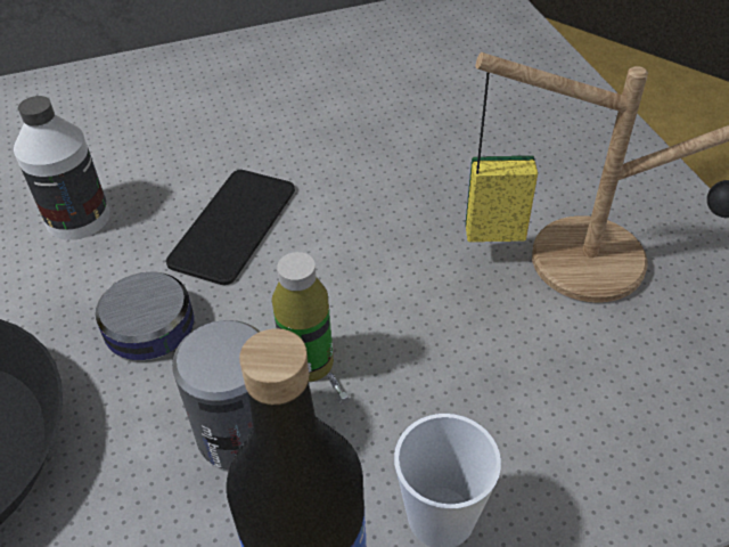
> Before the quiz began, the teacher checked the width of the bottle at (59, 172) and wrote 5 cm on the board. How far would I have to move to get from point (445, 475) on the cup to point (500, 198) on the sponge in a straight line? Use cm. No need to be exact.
roughly 20 cm
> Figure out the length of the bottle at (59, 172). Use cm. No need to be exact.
roughly 12 cm
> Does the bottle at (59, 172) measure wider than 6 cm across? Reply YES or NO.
NO
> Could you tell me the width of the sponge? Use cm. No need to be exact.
roughly 4 cm
